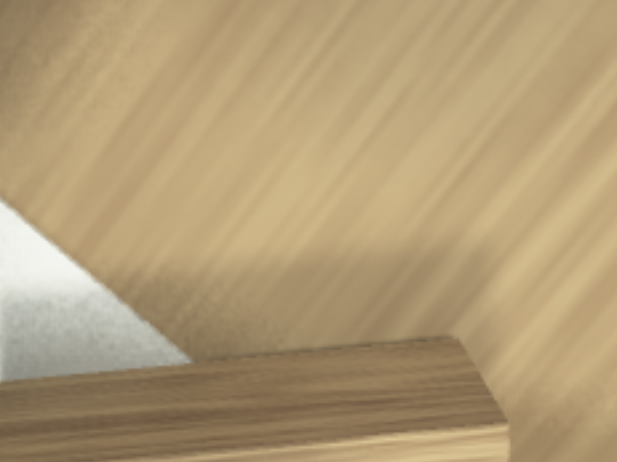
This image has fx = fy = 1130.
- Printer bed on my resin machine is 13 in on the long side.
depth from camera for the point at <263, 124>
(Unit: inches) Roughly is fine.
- 8 in
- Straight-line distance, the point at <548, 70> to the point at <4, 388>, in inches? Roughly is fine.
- 5 in
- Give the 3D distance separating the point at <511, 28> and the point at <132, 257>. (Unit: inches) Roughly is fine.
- 3 in
